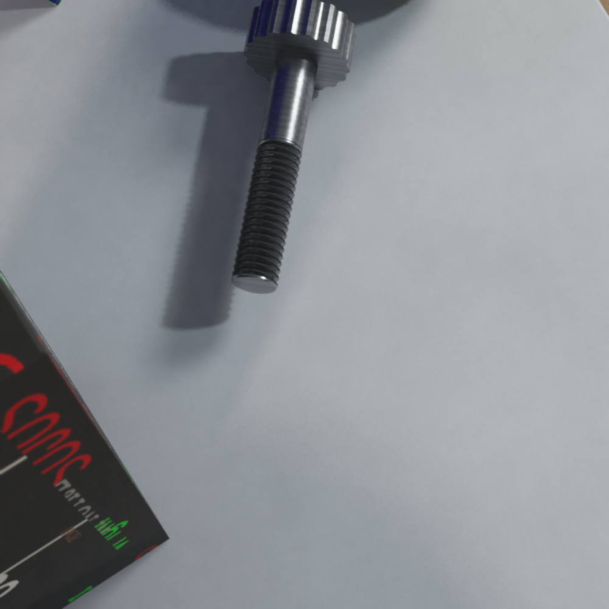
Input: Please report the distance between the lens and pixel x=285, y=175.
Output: roughly 41.1 cm
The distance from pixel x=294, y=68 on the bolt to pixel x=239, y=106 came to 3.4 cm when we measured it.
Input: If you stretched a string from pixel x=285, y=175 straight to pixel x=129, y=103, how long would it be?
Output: roughly 7.6 cm
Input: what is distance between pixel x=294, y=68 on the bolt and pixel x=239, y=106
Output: 3.4 cm
